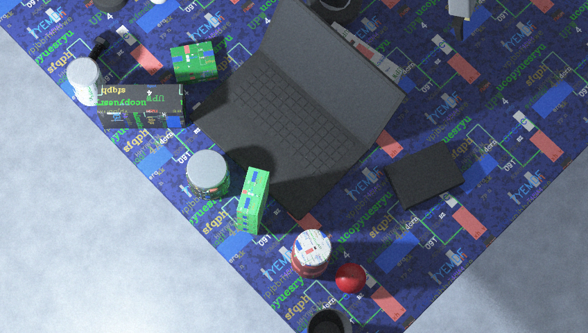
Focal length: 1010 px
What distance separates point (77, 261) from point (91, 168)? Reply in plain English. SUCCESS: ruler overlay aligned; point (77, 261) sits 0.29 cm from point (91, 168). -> Roughly 0.29 m. The 0.29 cm figure must have the wrong number or unit.
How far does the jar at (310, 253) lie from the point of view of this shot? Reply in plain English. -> 1.92 m.
